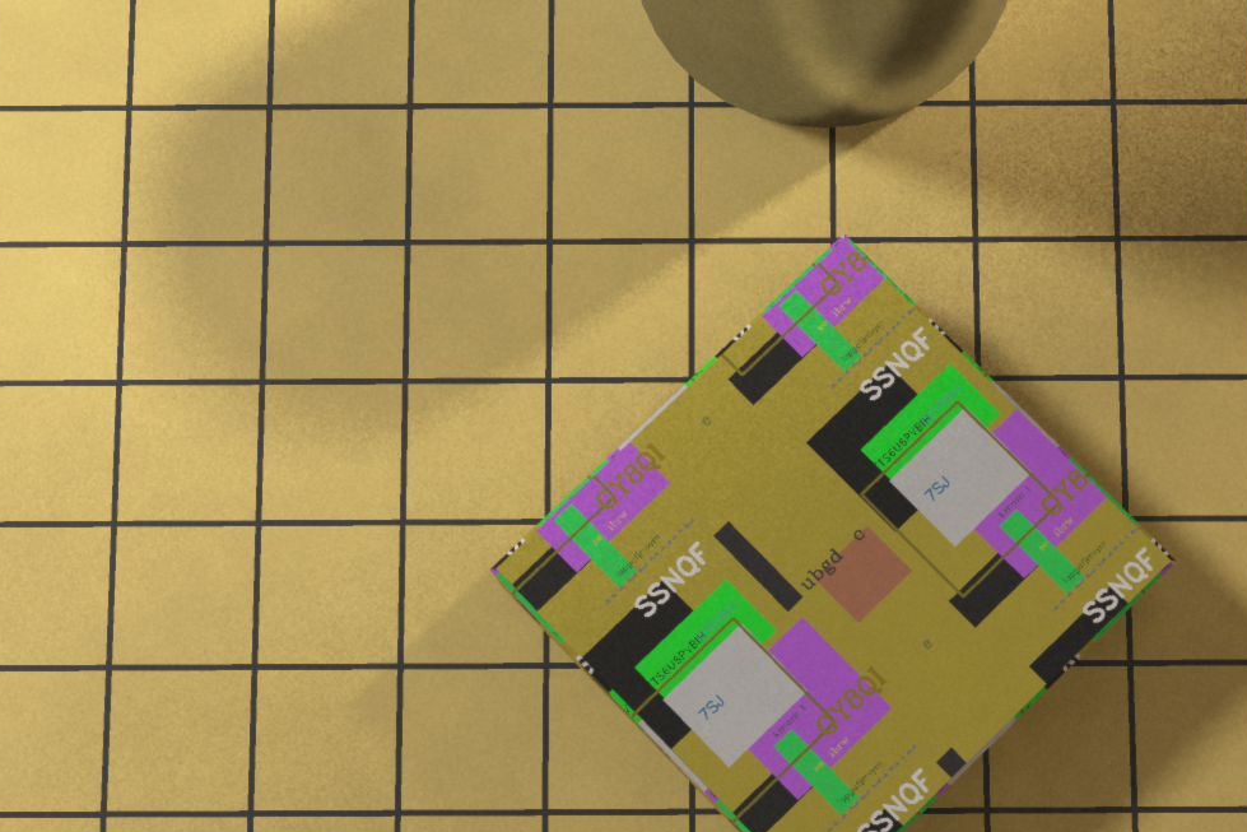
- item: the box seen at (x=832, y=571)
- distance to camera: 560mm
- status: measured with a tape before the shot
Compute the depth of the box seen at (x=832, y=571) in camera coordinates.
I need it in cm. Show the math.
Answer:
Distance ≈ 56.0 cm (as stated)
So the depth is 56.0 cm.
